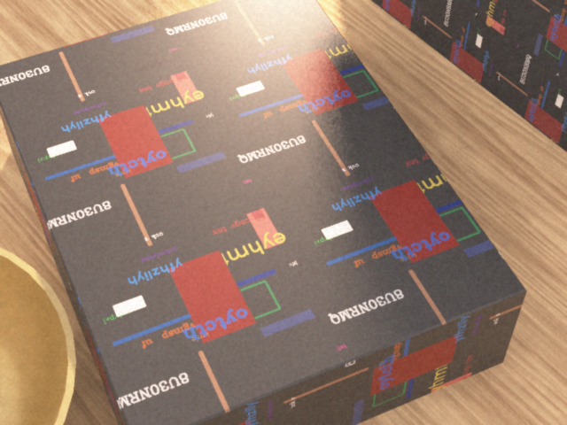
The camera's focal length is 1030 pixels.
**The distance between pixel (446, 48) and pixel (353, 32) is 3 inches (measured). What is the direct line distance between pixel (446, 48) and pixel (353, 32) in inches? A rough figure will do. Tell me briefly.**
It's 3 inches, as stated.

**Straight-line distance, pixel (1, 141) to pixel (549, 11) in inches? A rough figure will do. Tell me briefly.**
Straight line: 15 inches.

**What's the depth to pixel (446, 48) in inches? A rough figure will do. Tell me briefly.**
The camera is 31 inches from pixel (446, 48).

